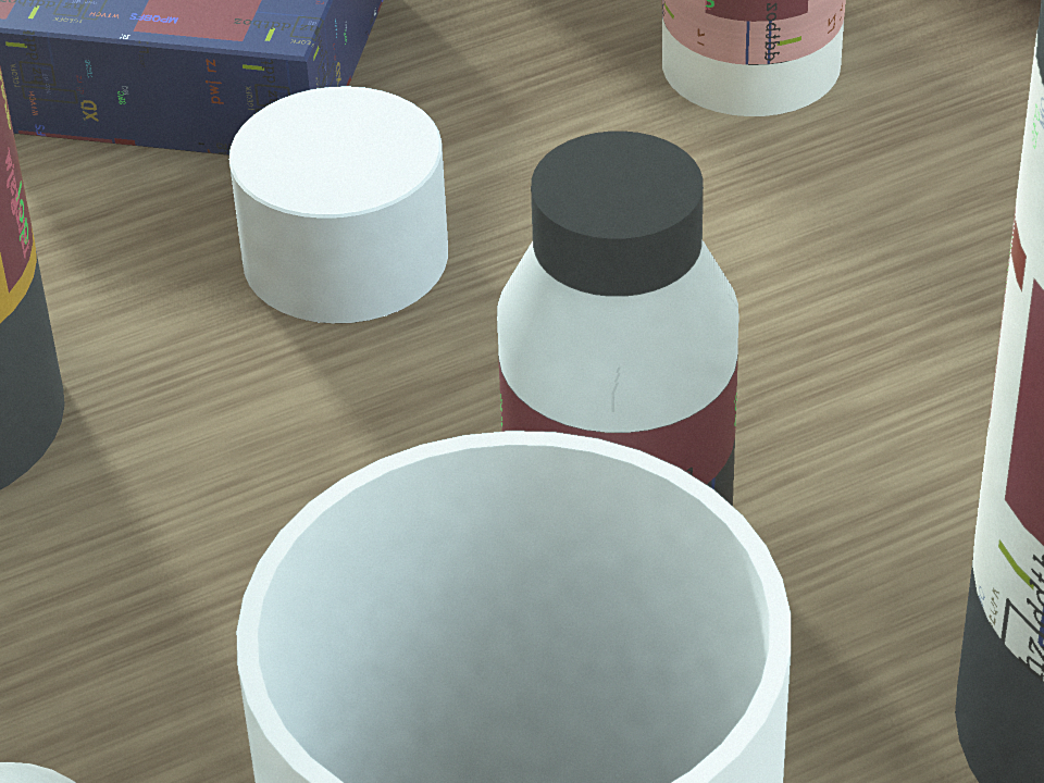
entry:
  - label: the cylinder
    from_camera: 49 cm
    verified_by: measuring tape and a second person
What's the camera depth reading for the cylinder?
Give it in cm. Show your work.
Depth = 49.0 cm, as given
There's nothing to calculate: the depth is 49.0 cm.
